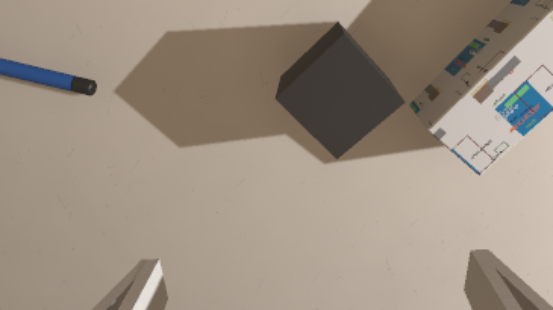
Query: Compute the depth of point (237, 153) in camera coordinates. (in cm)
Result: 29.3 centimeters
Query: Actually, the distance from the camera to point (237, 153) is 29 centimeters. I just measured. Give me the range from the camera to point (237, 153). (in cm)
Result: 29 centimeters
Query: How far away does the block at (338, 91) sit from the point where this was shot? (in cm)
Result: 21.7 centimeters
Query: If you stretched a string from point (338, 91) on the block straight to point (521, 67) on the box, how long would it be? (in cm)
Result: 9.5 centimeters
